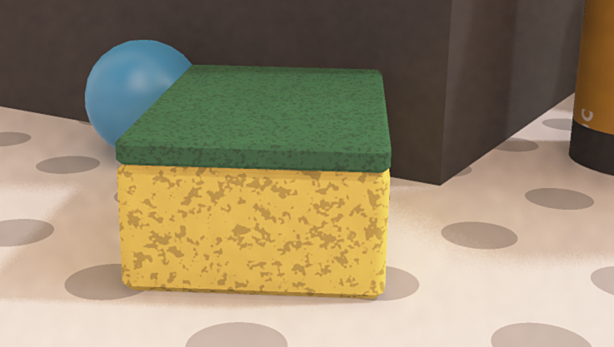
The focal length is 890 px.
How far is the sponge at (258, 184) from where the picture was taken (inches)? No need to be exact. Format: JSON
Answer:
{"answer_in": 8}
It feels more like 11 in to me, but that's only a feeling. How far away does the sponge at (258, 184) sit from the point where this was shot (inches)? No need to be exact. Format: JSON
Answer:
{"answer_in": 8}
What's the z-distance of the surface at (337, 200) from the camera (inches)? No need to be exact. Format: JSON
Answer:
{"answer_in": 8}
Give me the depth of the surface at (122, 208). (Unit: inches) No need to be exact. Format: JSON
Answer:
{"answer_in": 8}
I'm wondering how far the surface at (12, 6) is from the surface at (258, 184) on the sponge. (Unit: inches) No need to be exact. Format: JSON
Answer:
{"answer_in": 9}
